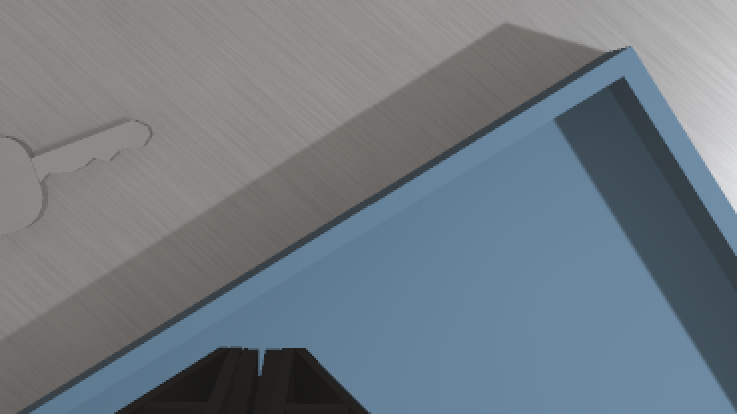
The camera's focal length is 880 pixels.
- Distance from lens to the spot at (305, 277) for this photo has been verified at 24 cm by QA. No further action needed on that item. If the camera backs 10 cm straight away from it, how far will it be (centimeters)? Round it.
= 34
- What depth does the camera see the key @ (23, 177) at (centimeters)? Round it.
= 24
